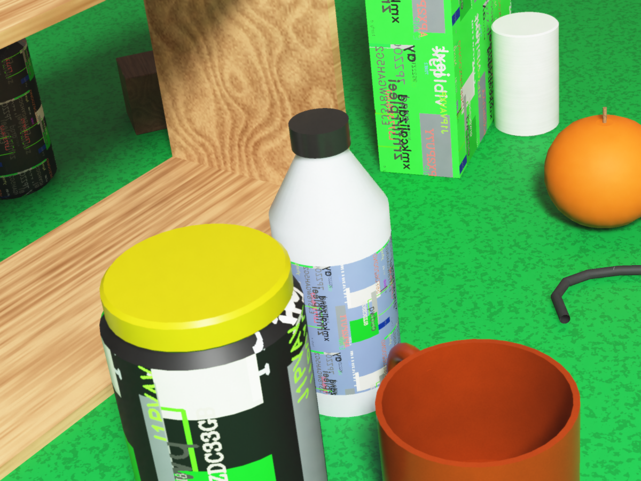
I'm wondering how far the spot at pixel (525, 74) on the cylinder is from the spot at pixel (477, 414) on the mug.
36.8 cm
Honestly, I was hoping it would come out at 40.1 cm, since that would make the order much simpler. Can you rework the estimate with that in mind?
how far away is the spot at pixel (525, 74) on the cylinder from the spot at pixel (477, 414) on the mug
36.8 cm
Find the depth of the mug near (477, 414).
58.9 cm
